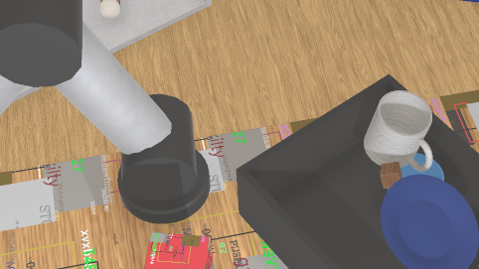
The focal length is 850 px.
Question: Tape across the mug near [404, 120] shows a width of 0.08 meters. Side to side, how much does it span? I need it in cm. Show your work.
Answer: Actual size = 8.0 cm (your figure)
Answer: 8.0 cm
